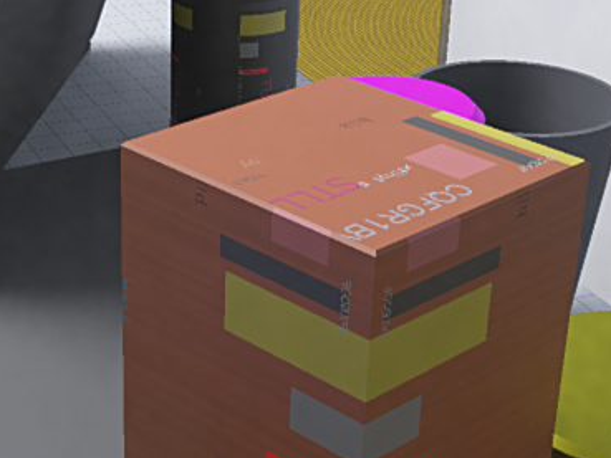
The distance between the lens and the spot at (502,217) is 12.2 inches.
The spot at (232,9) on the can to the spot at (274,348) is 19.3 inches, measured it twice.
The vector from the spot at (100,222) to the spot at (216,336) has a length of 17.3 inches.
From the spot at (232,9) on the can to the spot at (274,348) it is 19.3 inches.
